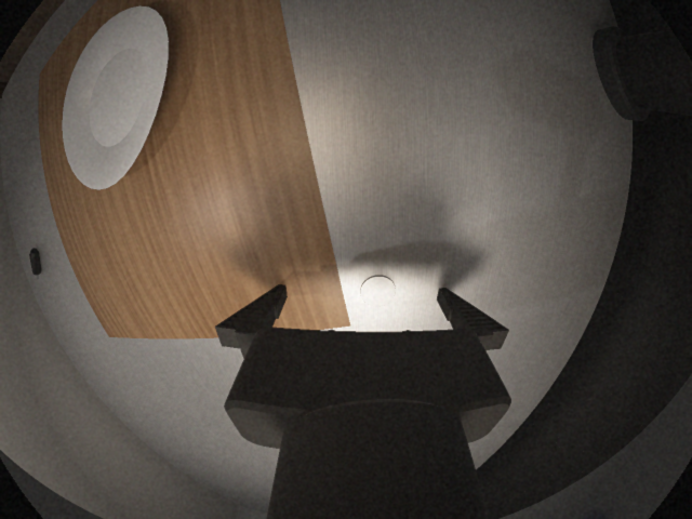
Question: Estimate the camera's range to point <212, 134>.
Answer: Around 122 mm

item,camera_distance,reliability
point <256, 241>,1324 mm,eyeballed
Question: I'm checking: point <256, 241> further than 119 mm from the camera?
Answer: Yep

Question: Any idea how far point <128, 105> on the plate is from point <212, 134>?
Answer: Around 85 mm

